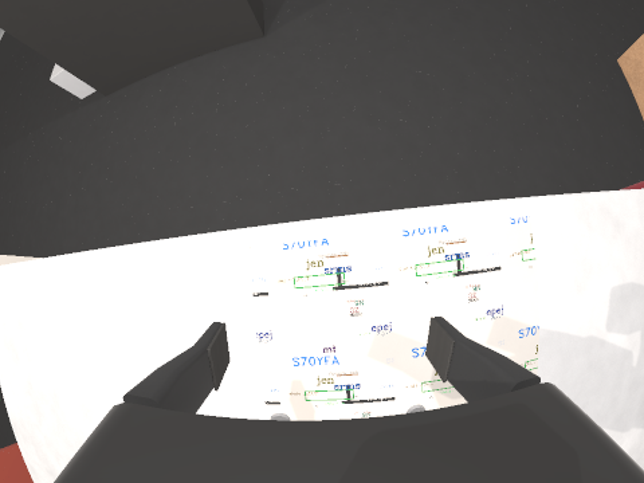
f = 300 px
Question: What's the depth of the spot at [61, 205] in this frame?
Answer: 106.8 centimeters

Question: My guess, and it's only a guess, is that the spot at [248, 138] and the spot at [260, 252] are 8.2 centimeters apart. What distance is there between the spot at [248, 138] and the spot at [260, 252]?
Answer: 84.3 centimeters

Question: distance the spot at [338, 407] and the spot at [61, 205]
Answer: 157.9 centimeters

